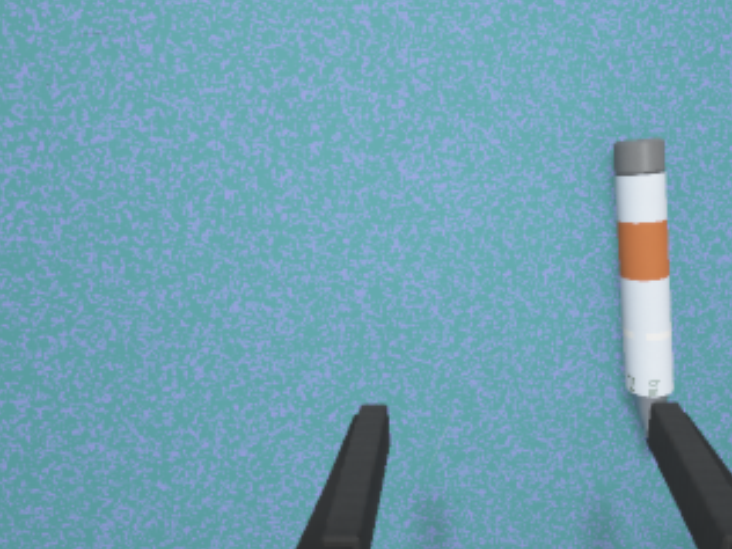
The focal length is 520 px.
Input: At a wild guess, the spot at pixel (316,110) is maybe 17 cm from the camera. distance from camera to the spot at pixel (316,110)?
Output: 16.3 cm
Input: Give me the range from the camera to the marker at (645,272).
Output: 15.7 cm
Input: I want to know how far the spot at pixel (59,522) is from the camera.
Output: 19.5 cm
